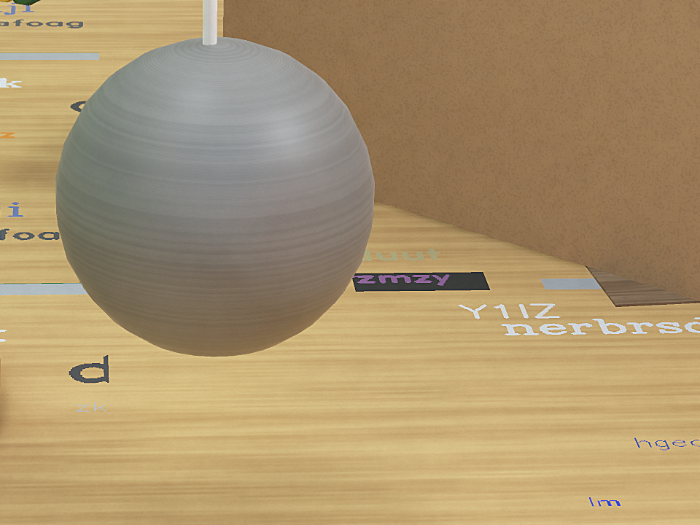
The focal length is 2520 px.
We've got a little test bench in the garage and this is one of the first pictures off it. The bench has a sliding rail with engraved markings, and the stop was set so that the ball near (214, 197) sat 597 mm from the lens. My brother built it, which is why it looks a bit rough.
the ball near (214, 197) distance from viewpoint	597 mm
